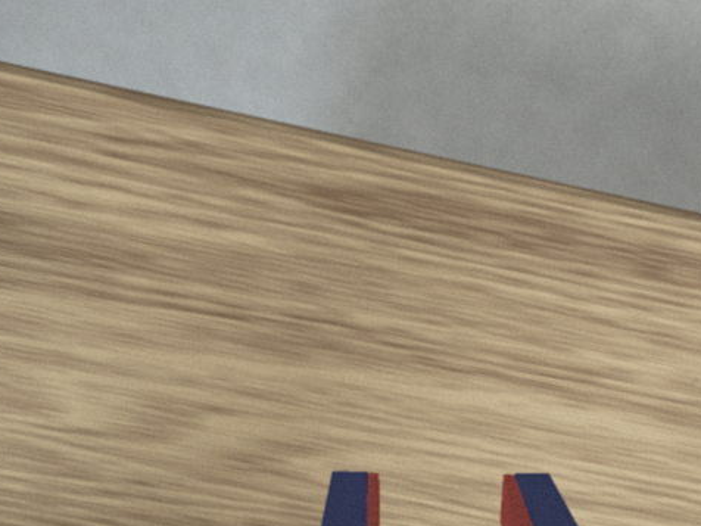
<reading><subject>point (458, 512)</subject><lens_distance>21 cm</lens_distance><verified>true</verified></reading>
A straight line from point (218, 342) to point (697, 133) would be 110.6 cm long.
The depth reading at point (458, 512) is 21 cm.
